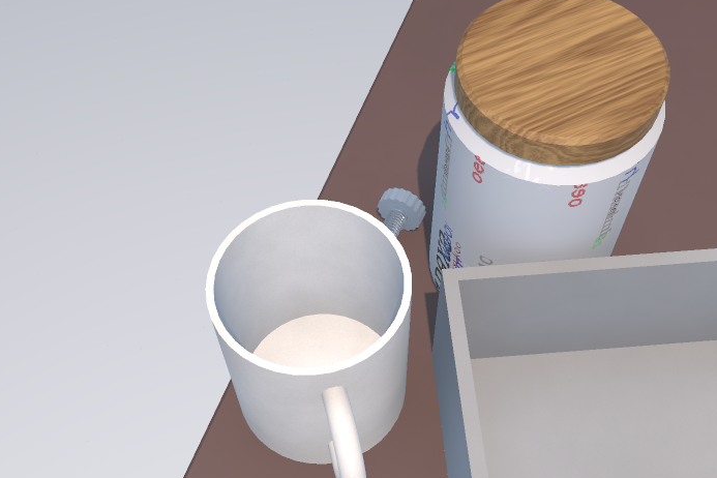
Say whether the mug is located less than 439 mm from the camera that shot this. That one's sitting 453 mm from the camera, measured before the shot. No
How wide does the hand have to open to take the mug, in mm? 79 mm
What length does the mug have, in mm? 122 mm end to end.
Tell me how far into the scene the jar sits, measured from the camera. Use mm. The depth is 325 mm.
